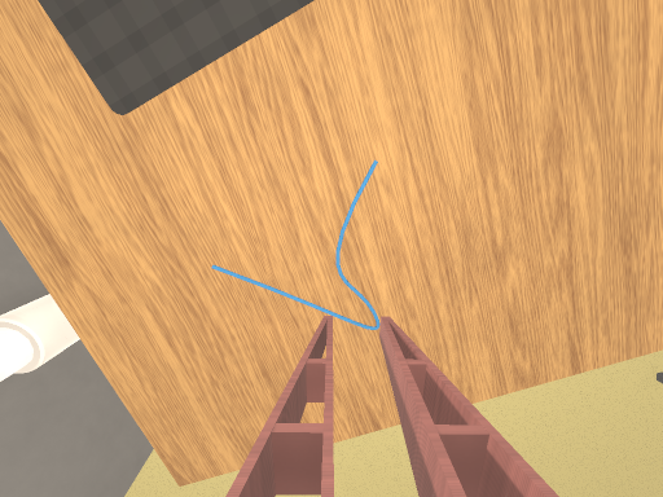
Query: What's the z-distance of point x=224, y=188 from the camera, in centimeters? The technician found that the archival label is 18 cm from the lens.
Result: 35.2
